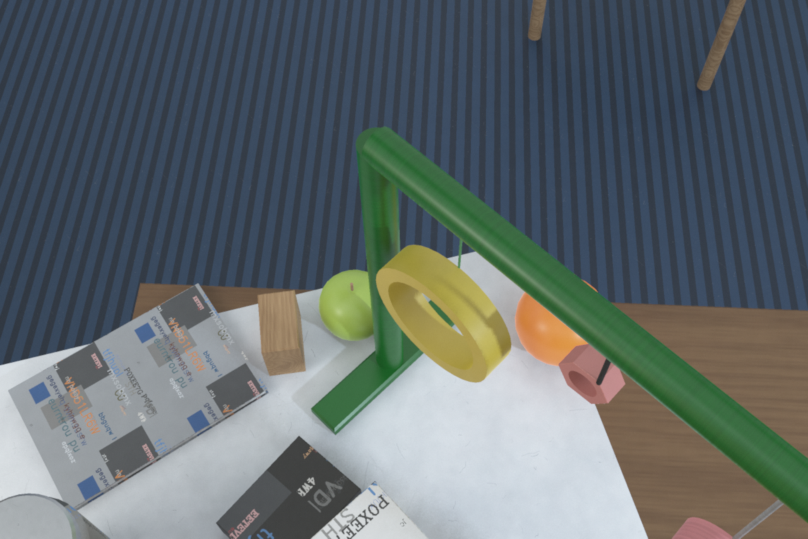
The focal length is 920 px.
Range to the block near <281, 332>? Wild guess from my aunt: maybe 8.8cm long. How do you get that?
True size: about 7.2 cm
Opposite edges: (277, 292), (284, 373)
Size in pixels = sqrt((284 - 277)^2 + (373 - 292)^2) = 81 px
Depth = focal length * true size / size in pixels = 920 * 7.2 / 81 = 81.8 cm
